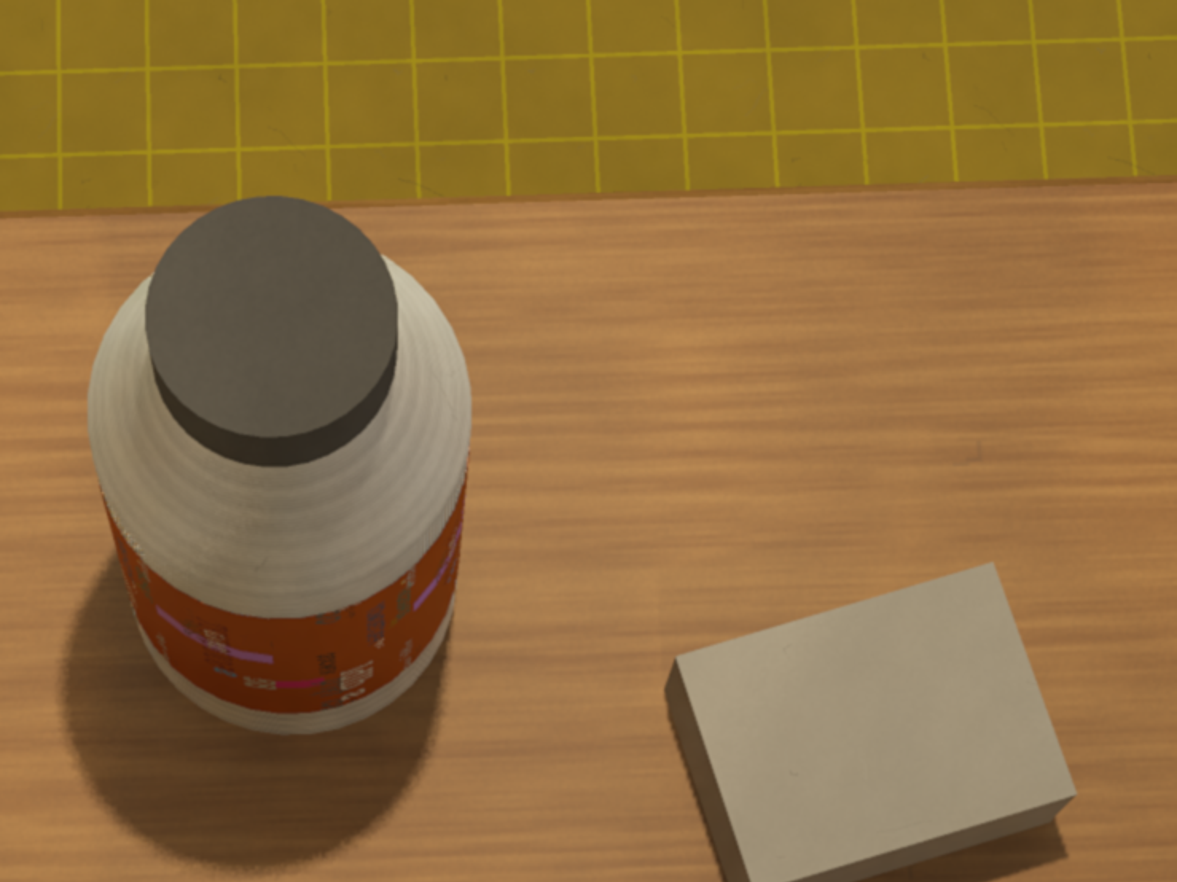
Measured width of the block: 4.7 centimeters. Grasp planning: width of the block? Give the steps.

Real size = 4.7 cm, as given
So the width is 4.7 cm.
